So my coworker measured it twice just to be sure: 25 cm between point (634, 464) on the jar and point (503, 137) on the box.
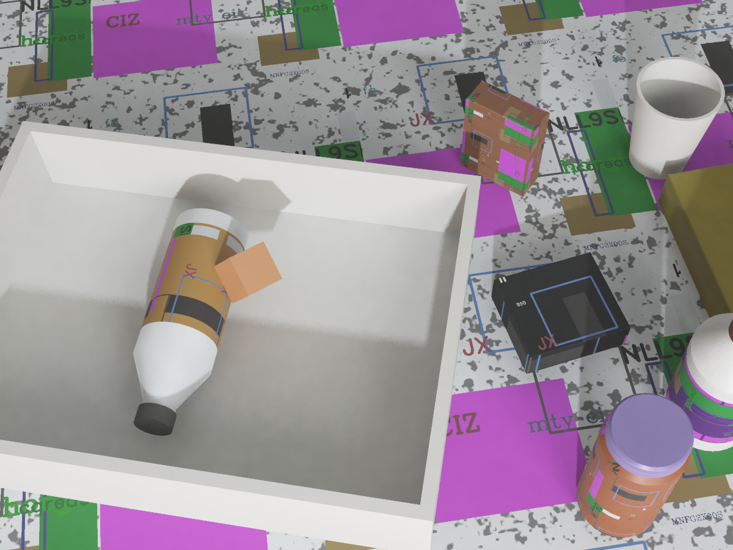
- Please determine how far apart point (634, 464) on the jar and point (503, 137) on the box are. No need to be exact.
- 25 cm.
